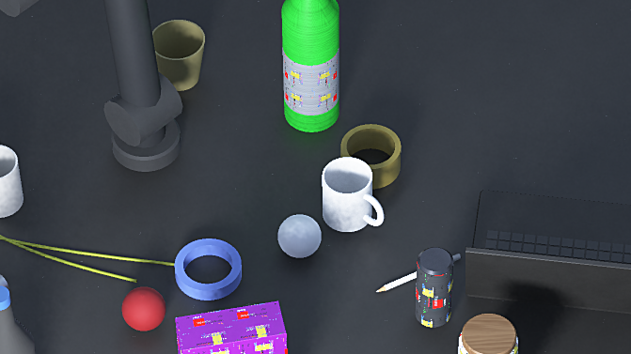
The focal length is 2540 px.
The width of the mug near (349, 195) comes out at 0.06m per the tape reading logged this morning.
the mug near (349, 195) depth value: 3.01m
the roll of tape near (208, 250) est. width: 0.08m
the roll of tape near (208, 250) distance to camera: 3.05m
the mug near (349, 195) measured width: 0.06m
